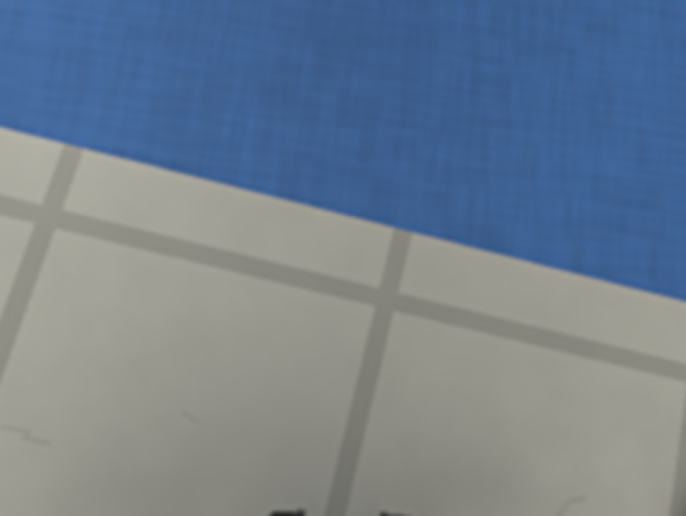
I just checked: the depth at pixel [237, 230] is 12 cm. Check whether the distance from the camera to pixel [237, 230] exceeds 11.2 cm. Yes.
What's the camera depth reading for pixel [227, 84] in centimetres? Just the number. 13
